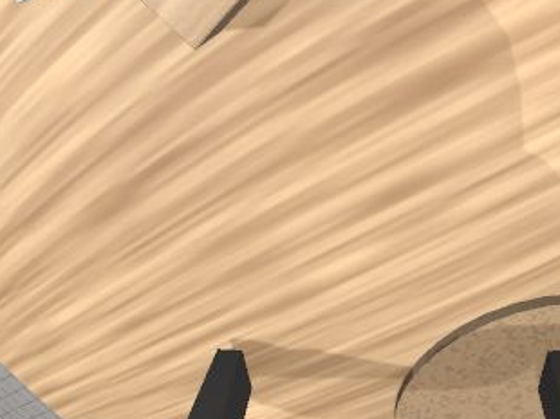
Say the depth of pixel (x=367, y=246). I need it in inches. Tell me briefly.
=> Seen from the camera, pixel (x=367, y=246) lies at a depth of 5 inches.
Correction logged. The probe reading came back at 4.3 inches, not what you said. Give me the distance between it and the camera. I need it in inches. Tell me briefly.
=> The z-distance from the camera to pixel (x=367, y=246) is 4.3 inches.
